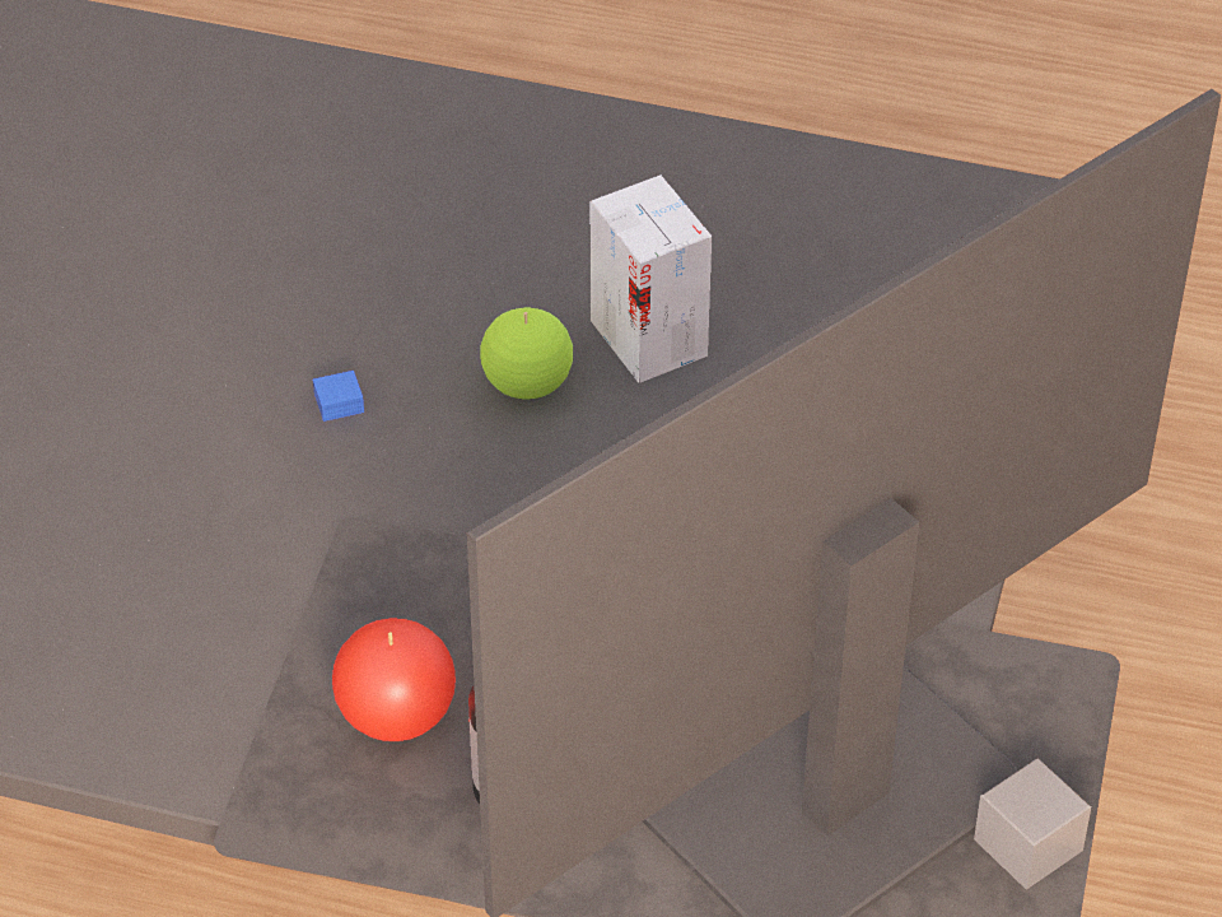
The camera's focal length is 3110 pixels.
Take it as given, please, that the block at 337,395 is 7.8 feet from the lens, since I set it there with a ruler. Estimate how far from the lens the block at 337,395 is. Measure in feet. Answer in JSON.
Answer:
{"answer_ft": 7.8}
